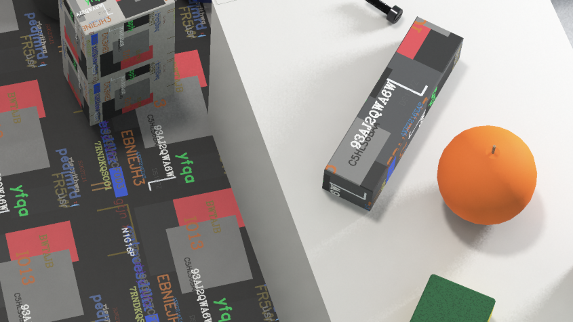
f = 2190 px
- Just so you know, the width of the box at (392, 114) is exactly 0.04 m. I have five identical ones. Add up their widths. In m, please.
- 0.2 m
